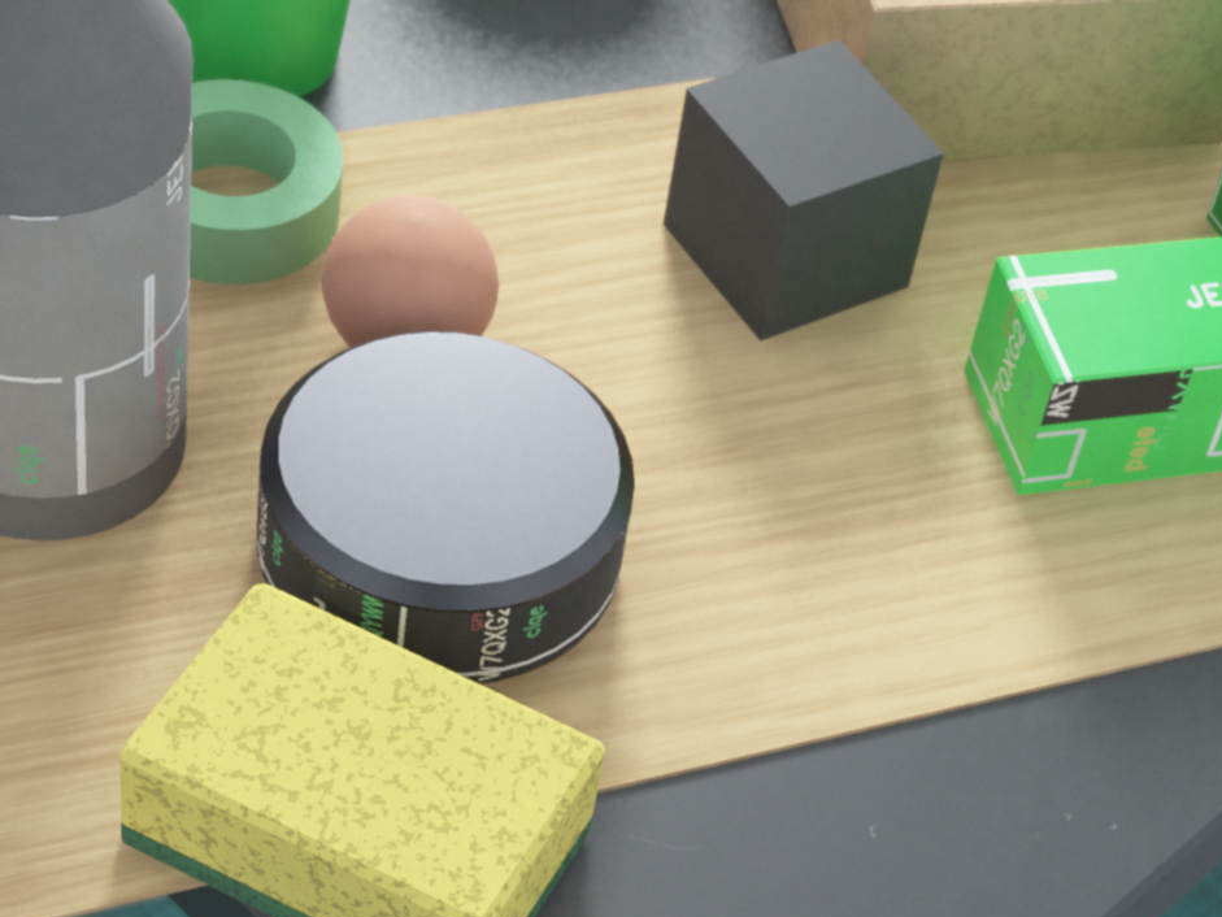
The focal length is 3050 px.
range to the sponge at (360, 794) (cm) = 62.9
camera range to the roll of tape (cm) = 75.5
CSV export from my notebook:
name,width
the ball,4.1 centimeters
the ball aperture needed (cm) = 4.1
